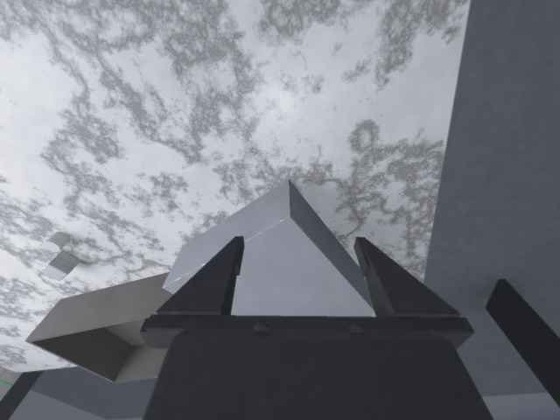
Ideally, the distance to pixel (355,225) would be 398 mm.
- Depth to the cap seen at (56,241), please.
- 269 mm
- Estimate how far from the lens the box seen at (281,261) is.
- 215 mm
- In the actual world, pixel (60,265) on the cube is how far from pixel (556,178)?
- 2030 mm
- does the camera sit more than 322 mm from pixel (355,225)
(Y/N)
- N
